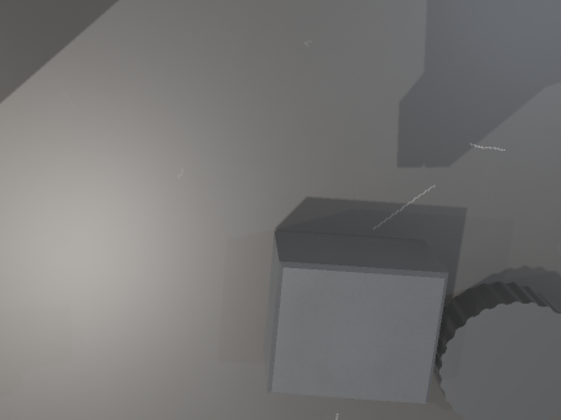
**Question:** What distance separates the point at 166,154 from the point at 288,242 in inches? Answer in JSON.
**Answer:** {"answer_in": 2.1}

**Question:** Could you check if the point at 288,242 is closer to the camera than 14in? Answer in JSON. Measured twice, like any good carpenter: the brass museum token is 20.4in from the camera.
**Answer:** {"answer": true}

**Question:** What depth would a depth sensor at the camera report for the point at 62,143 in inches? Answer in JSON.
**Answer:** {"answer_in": 10.1}

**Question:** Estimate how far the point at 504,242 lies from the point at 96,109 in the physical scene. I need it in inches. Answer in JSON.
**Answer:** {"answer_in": 6.2}

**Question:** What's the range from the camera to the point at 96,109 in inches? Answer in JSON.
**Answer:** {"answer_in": 10}

